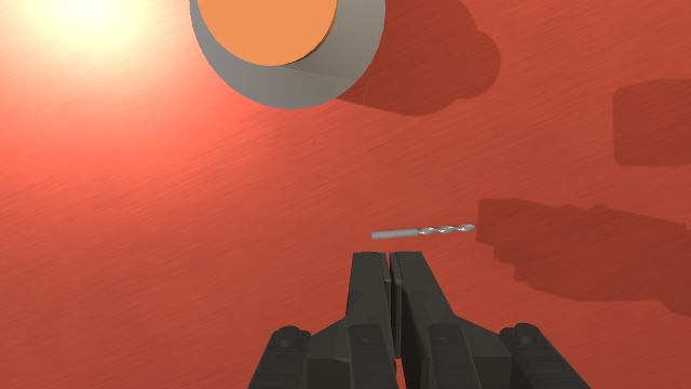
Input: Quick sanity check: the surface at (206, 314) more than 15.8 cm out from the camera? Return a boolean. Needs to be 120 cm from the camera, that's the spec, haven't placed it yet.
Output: True
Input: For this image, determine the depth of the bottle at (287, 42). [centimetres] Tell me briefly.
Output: Estimated at 9.3 cm.
